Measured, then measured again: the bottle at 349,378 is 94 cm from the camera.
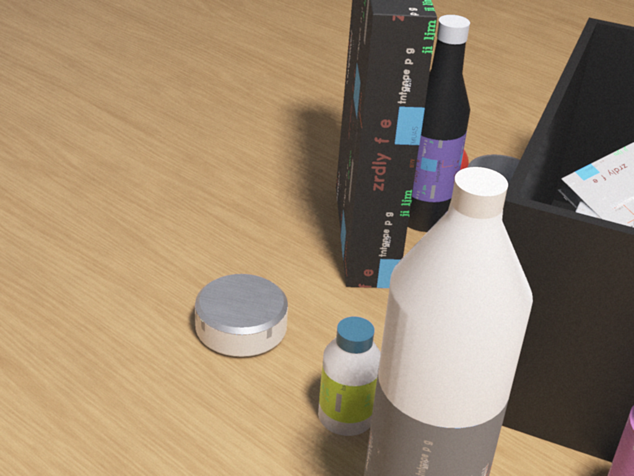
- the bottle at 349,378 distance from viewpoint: 94 cm
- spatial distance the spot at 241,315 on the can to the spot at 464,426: 38 cm
